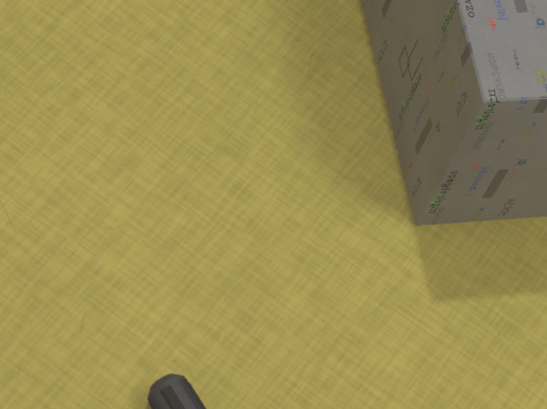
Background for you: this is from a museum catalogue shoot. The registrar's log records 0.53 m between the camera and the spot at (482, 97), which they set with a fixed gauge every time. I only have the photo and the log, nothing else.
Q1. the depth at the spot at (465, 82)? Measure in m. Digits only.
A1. 0.541

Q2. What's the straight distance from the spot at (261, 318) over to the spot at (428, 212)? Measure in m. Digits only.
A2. 0.06

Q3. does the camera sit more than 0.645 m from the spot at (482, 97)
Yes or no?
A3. no

